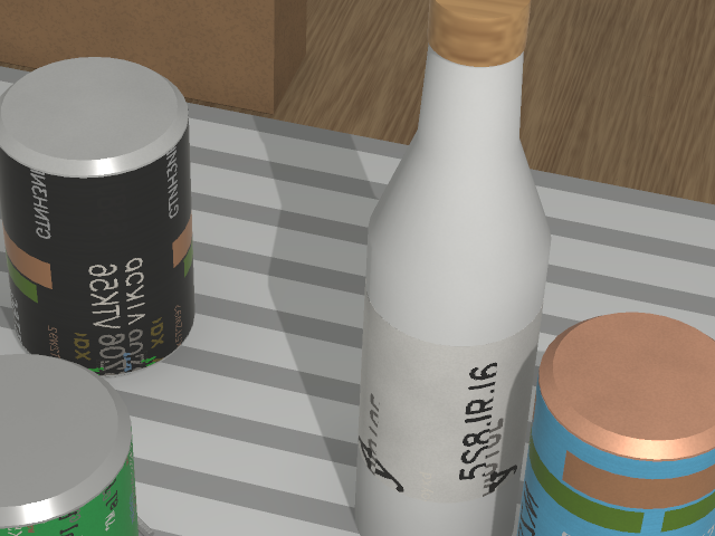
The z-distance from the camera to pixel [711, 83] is 234.4 cm.
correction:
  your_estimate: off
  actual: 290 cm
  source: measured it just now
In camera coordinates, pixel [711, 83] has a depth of 290 cm.
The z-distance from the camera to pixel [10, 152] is 85.9 cm.
